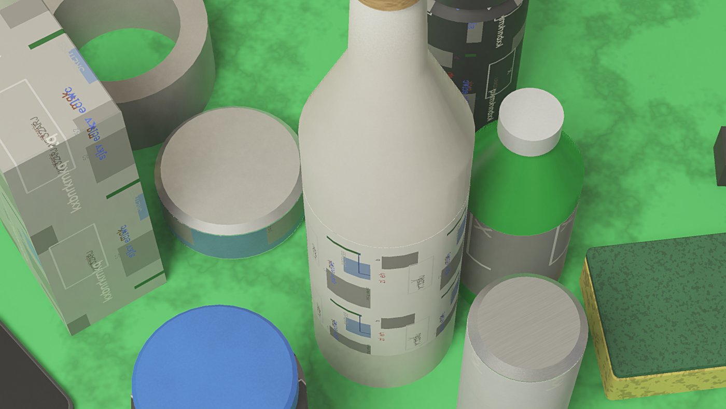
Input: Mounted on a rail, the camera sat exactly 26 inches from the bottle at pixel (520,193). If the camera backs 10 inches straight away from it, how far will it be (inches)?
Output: 36
